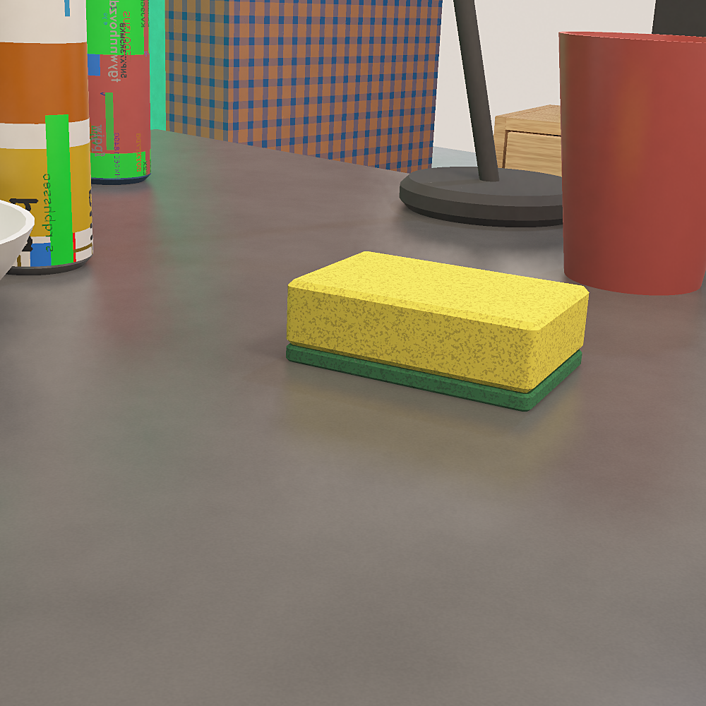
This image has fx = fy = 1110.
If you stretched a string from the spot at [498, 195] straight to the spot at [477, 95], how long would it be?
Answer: Around 6.9 centimetres.
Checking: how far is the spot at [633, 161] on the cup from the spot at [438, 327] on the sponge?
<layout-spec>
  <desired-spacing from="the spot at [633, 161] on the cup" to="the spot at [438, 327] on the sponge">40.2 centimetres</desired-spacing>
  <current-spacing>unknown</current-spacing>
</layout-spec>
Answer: I'd say 16.8 centimetres.
